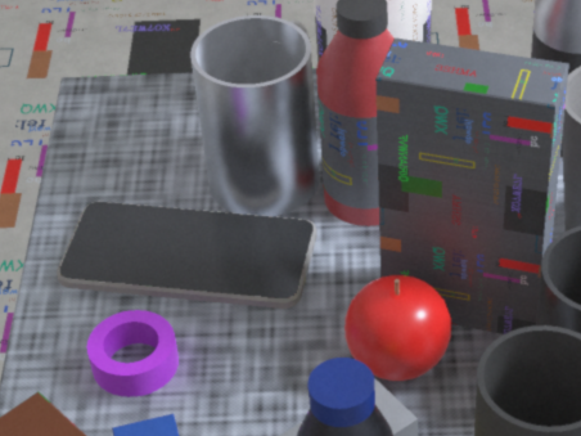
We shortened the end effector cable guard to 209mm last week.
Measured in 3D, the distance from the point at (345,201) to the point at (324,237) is 26mm.
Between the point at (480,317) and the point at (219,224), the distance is 182mm.
